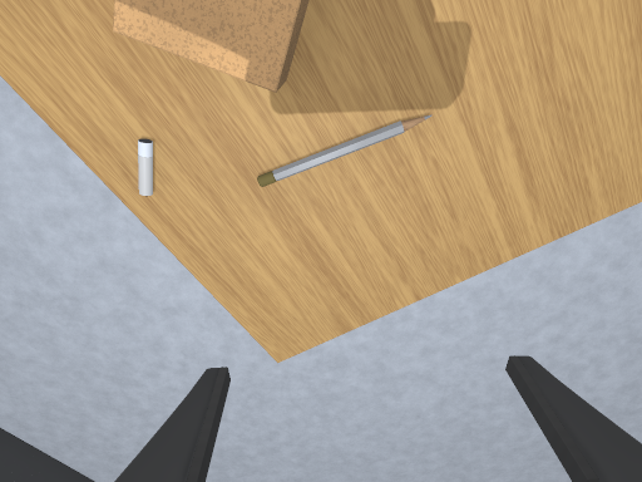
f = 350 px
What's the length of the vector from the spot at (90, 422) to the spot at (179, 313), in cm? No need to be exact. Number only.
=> 83
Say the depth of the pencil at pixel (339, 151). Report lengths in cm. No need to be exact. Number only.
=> 27
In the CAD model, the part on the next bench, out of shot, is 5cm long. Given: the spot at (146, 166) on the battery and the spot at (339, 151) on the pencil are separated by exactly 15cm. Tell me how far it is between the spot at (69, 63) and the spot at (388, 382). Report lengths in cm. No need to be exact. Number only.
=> 147
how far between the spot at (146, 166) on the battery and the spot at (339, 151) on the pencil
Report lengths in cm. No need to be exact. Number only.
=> 15
